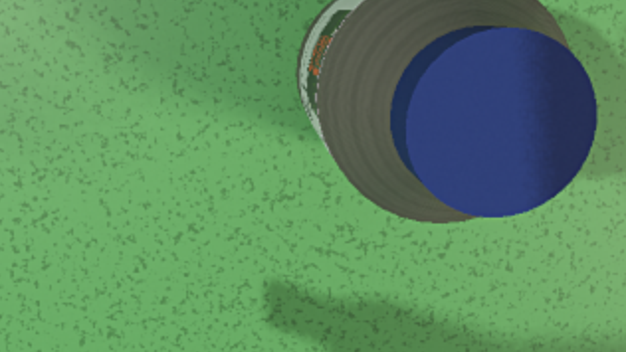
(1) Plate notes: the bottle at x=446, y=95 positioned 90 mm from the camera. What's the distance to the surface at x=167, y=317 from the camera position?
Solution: The camera is 173 mm from the surface at x=167, y=317.
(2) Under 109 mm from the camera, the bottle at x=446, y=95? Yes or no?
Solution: yes
